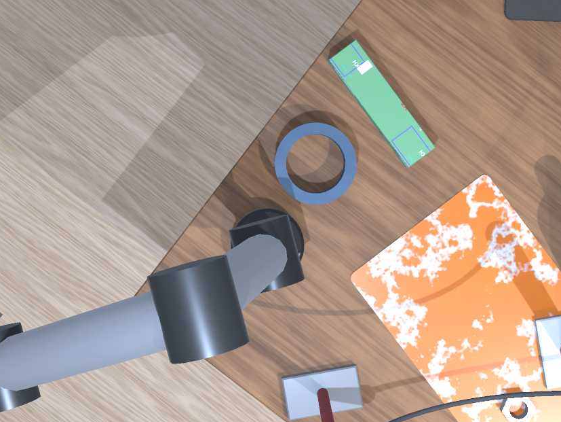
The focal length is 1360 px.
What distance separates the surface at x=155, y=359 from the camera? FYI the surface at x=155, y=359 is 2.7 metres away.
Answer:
According to the information above, 2.7 metres.
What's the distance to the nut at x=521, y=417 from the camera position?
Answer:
That's 1.78 metres.
